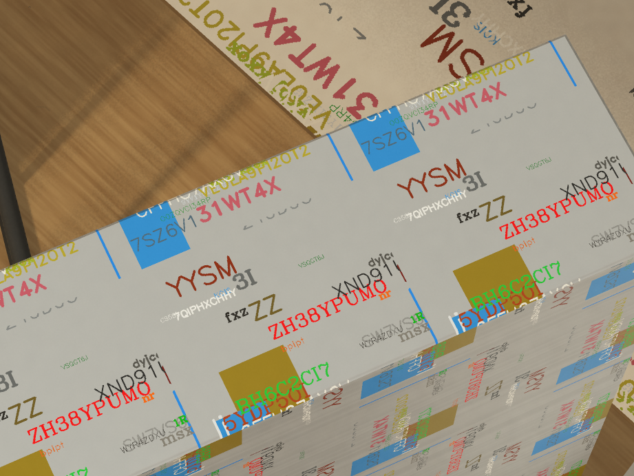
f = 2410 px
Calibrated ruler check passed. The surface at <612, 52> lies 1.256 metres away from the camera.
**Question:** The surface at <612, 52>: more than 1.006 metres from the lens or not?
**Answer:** yes

